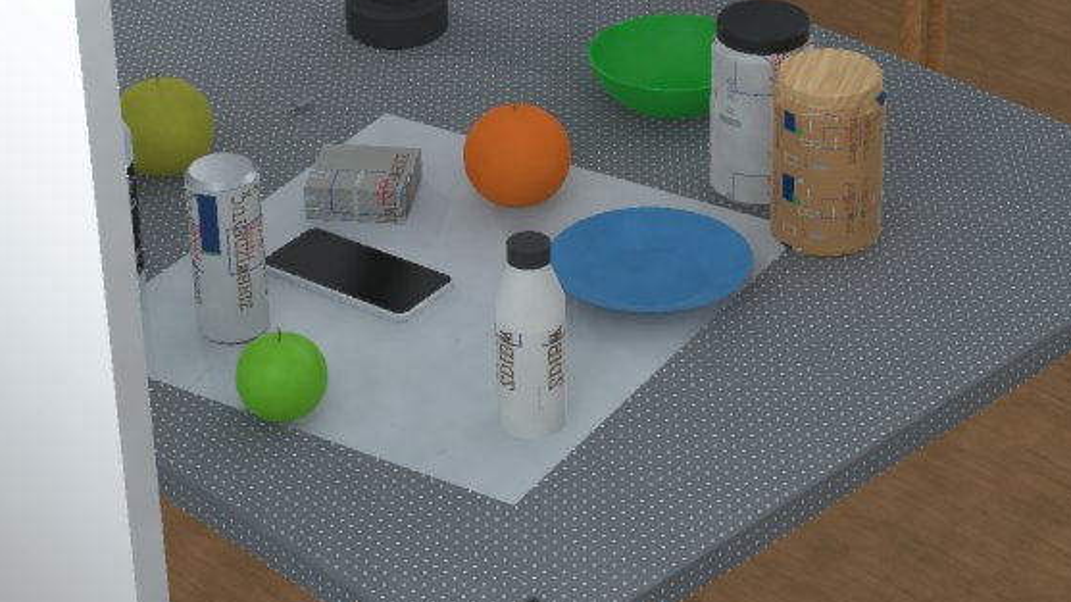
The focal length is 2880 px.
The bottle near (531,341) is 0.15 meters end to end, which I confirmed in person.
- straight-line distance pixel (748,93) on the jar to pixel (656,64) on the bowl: 0.26 meters
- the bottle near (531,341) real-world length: 0.15 meters
